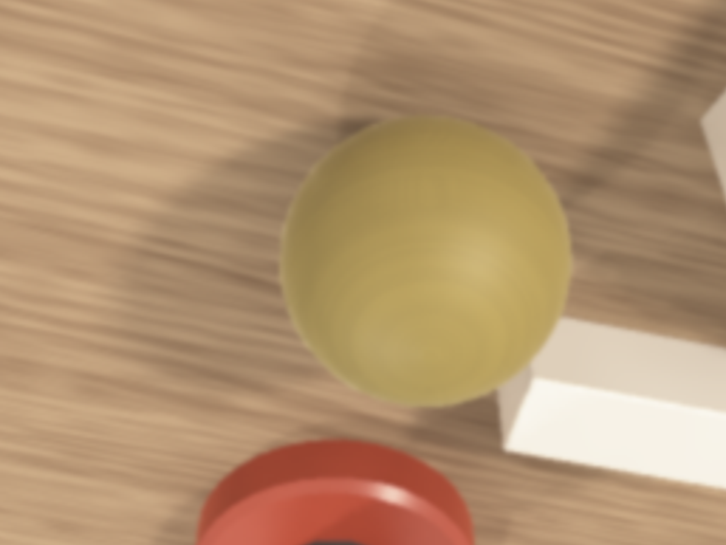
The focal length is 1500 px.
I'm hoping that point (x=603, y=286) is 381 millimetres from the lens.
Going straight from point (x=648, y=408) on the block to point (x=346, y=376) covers 96 millimetres.
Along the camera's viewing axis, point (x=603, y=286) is 424 millimetres out.
